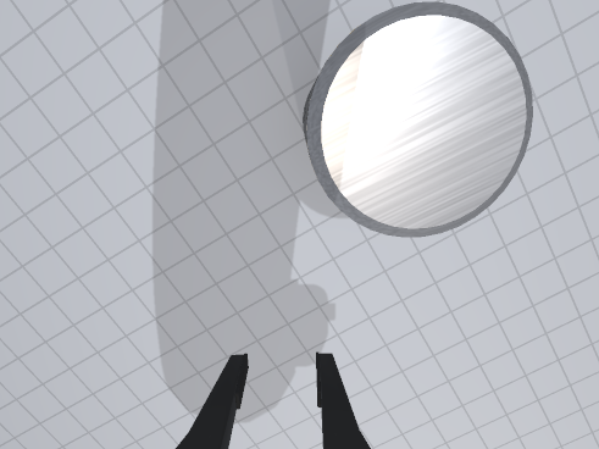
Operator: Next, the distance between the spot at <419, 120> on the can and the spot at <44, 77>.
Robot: It's about 211 mm.
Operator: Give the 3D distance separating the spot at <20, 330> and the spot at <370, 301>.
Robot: Straight line: 230 mm.
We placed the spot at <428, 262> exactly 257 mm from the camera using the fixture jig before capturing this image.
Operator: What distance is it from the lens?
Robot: Depth: 257 mm.
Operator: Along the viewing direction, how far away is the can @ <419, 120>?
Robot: It's 117 mm away.
